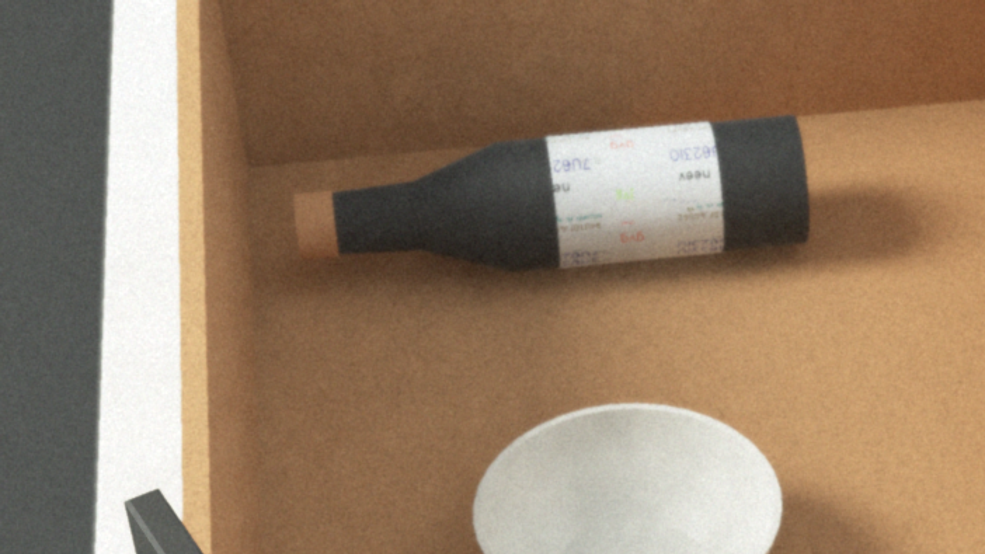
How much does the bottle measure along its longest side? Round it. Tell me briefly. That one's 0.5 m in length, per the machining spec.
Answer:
0.5 m end to end.
